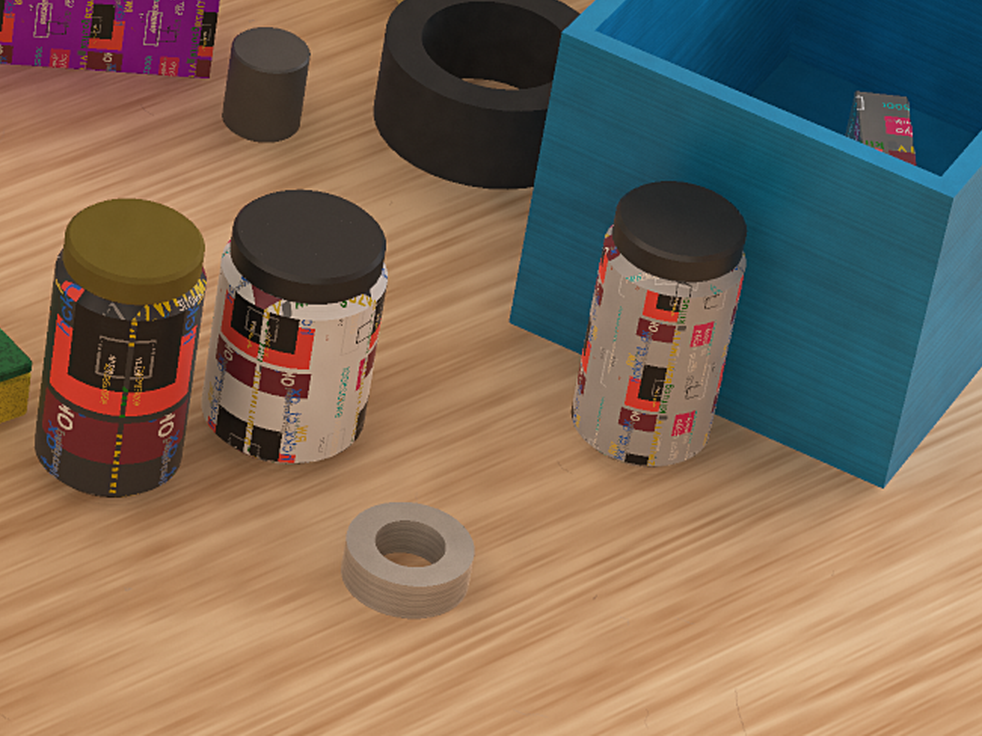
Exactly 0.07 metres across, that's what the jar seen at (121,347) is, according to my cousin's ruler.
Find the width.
The width of the jar seen at (121,347) is 0.07 metres.
